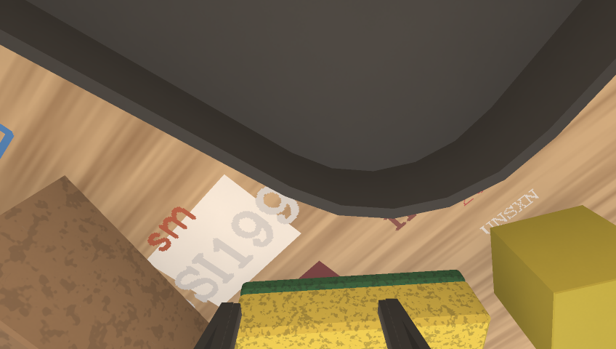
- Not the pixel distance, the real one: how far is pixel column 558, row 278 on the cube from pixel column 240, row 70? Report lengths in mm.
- 118 mm
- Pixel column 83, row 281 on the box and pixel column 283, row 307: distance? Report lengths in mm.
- 67 mm
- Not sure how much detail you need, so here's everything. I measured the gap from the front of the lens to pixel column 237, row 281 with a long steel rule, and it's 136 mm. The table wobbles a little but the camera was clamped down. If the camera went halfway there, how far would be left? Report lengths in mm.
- 68 mm
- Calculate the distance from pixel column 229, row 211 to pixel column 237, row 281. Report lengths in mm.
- 34 mm
